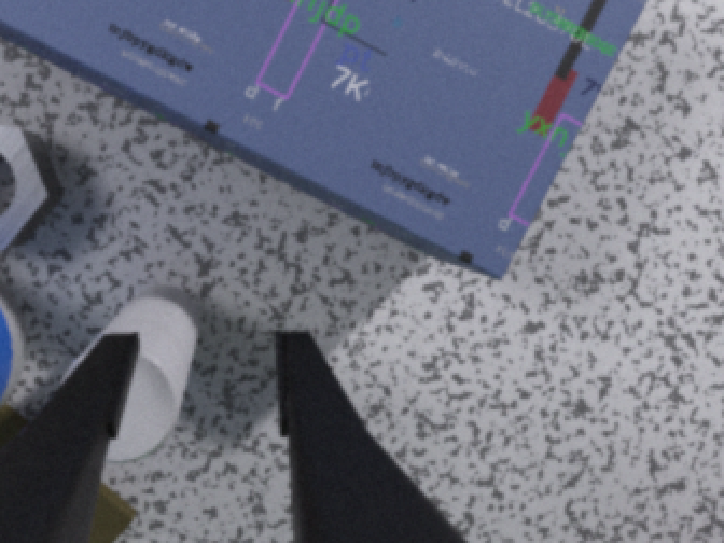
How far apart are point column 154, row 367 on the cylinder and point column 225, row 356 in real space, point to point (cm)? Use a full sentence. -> A string stretched from point column 154, row 367 on the cylinder to point column 225, row 356 would measure 9.1 centimetres.
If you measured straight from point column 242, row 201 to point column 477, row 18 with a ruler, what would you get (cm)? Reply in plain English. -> Straight-line distance, point column 242, row 201 to point column 477, row 18: 9.7 centimetres.
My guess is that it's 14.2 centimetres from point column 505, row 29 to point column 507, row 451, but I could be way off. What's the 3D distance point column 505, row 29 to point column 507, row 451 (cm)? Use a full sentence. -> The distance from point column 505, row 29 to point column 507, row 451 is 15.4 centimetres.
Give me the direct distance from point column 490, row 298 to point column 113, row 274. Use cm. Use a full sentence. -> A straight line from point column 490, row 298 to point column 113, row 274 would be 13.6 centimetres long.
